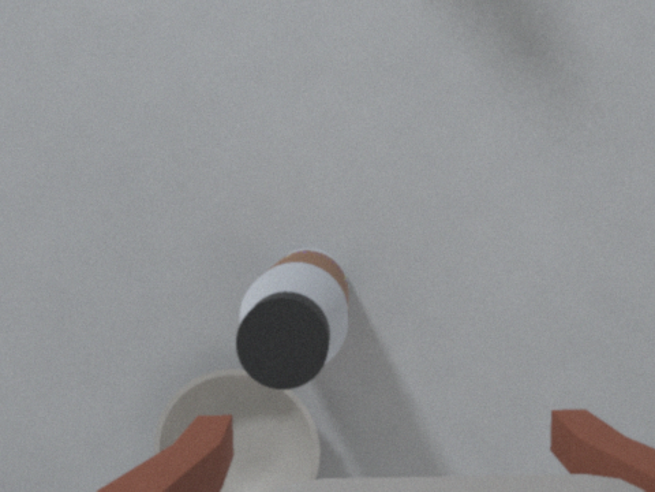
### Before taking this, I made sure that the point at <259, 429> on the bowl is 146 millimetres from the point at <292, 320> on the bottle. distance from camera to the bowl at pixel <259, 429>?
approx. 294 millimetres

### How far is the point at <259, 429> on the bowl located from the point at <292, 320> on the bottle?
146 millimetres

